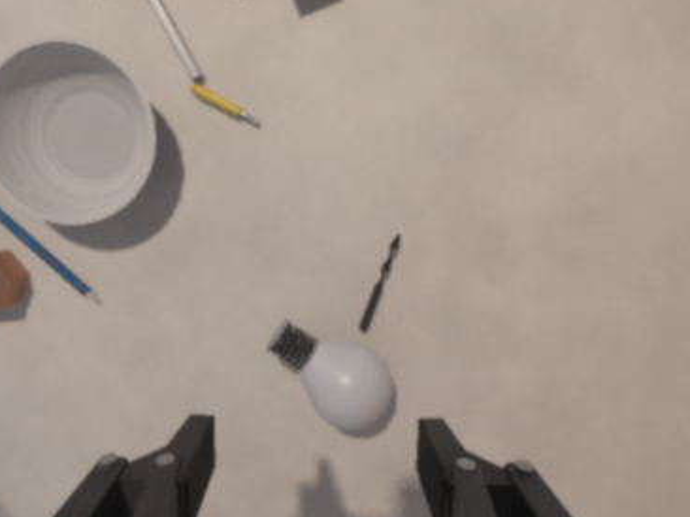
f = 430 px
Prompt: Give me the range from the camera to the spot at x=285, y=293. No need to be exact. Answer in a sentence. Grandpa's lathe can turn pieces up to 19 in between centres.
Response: The spot at x=285, y=293 has a depth from the camera of 12 in.

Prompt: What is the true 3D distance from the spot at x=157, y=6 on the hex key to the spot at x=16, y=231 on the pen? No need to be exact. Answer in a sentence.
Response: The spot at x=157, y=6 on the hex key and the spot at x=16, y=231 on the pen are 7 in apart.

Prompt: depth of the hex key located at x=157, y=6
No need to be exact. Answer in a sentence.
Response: The z-distance from the camera to the hex key located at x=157, y=6 is 10 in.

